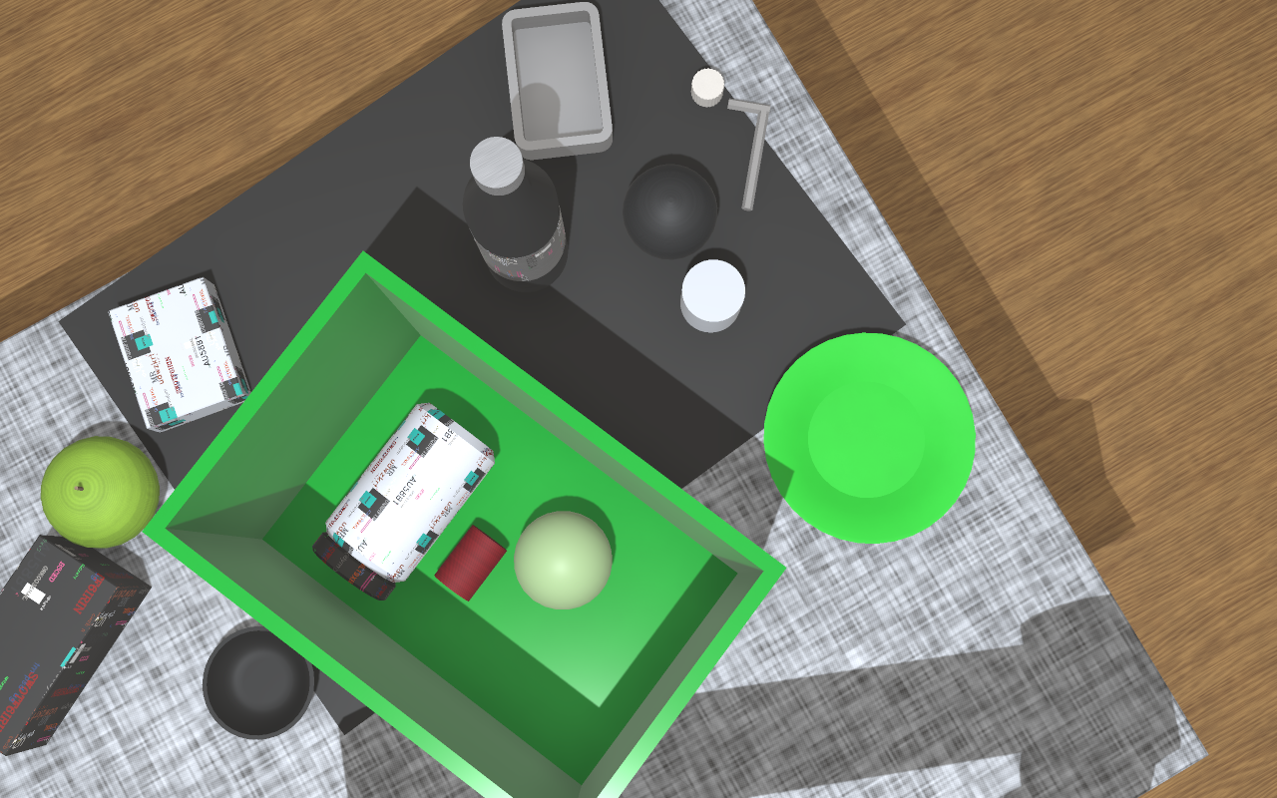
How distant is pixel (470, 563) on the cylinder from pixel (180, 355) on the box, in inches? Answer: 9.8 inches
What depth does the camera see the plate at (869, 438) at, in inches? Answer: 41.6 inches
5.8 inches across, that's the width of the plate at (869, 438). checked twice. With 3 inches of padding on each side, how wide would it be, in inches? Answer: 11.8 inches
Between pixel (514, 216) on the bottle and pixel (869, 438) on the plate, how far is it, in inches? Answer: 12.4 inches
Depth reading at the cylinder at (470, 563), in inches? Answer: 40.1 inches
